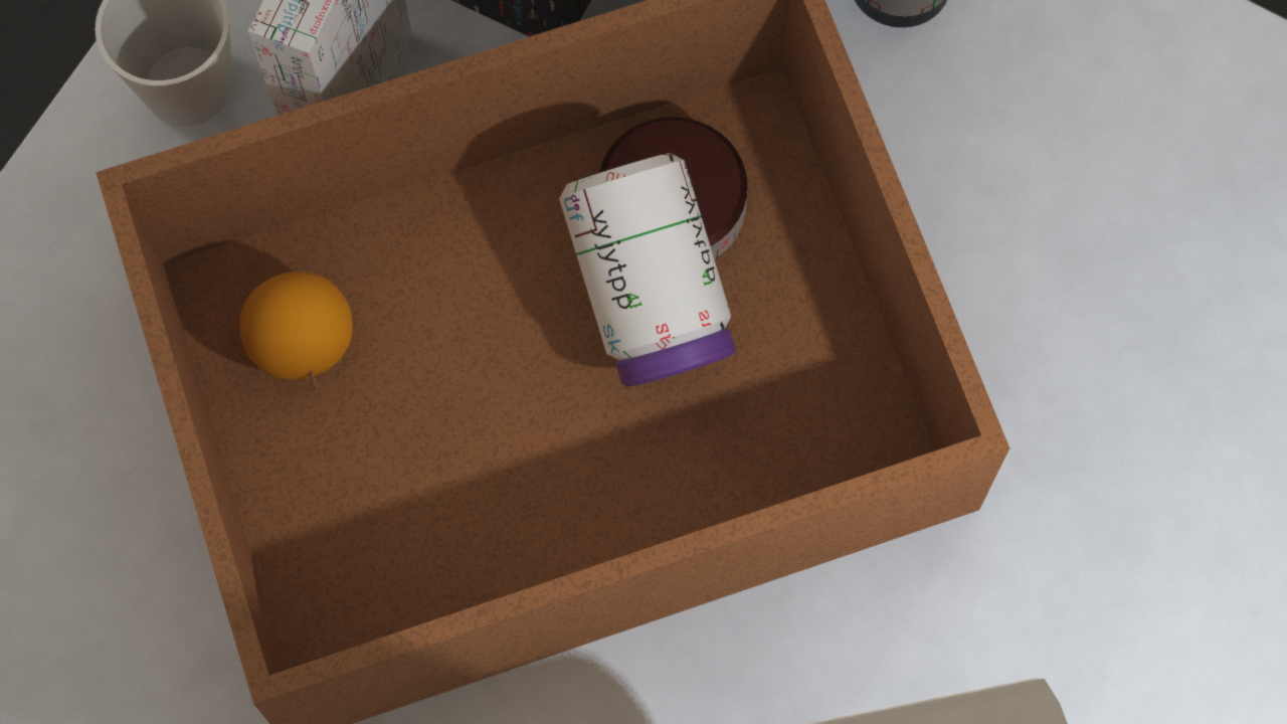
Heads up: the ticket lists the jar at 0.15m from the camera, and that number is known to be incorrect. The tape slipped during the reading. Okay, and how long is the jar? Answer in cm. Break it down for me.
Depth ≈ 128.5 cm
Opposite edges: (618, 167), (680, 372)
Apparent size = √((680 - 618)² + (372 - 167)²) = 214 px
Focal length ≈ 2410 px
True size = depth · apparent size / focal length = 128.5 · 214 / 2410 = 11.4 cm
